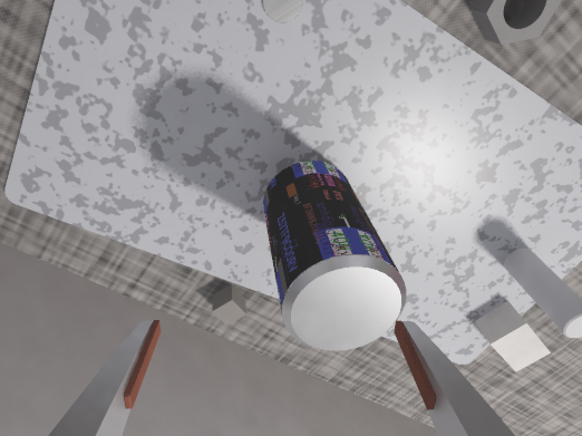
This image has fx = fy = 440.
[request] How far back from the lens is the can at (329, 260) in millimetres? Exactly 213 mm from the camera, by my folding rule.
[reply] 213 mm
